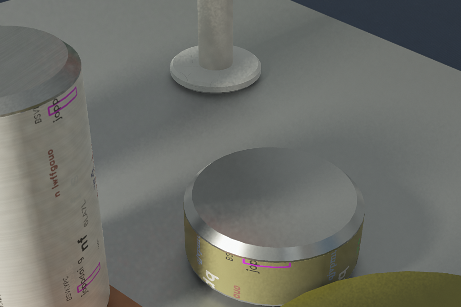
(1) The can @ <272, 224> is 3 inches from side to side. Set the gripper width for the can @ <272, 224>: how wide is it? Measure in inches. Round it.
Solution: 3 inches
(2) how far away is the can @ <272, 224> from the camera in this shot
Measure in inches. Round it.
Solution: 12 inches
